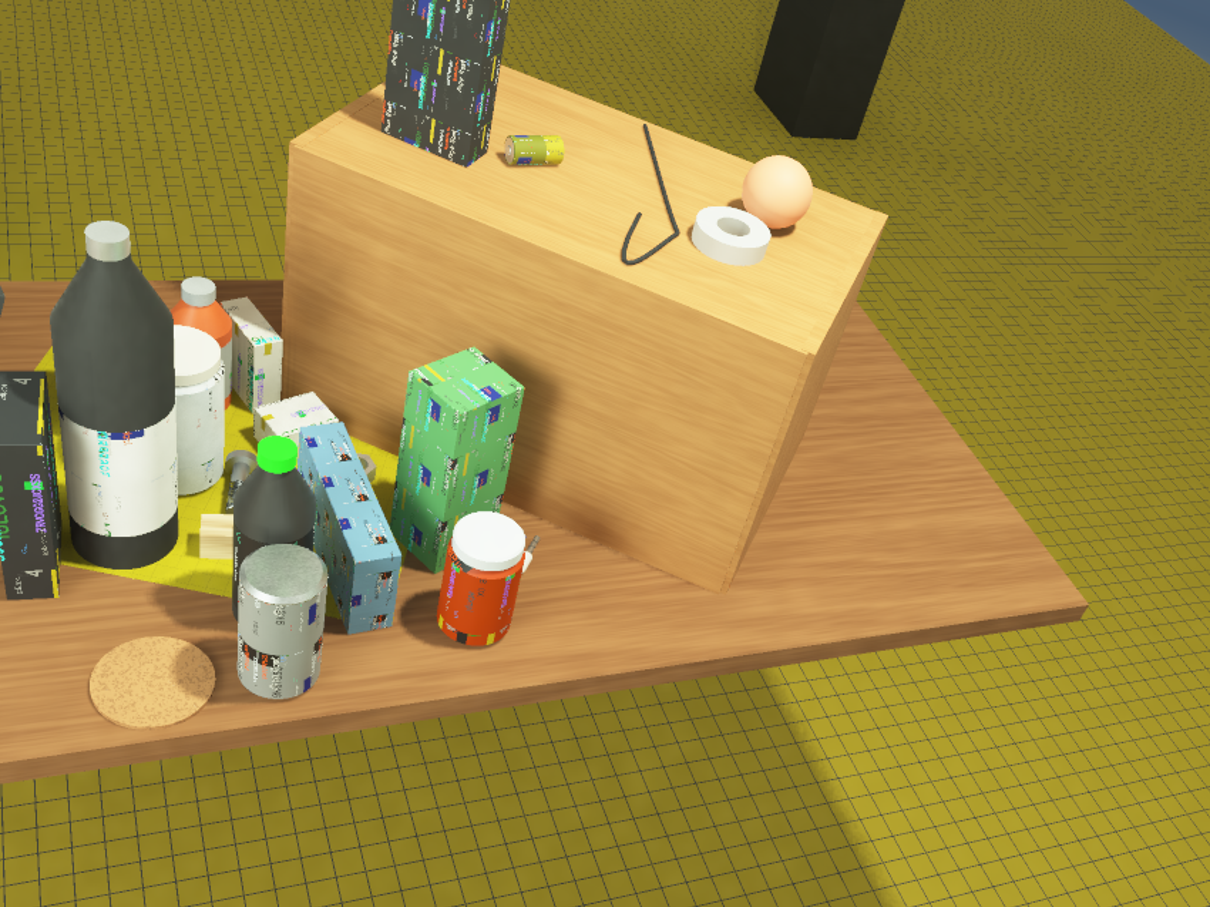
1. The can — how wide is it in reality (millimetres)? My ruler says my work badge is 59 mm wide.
~64 mm.
